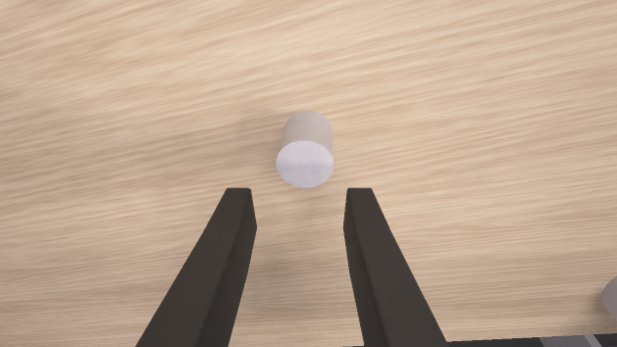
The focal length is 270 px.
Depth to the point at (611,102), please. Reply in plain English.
The point at (611,102) has a depth from the camera of 0.112 m.
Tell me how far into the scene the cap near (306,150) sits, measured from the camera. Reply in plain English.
The depth of the cap near (306,150) is 0.101 m.
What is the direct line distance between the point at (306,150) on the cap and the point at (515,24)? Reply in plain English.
The point at (306,150) on the cap and the point at (515,24) are 0.086 m apart.
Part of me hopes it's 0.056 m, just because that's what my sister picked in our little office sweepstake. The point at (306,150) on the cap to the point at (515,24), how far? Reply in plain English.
Measured in 3D, the distance from the point at (306,150) on the cap to the point at (515,24) is 0.086 m.
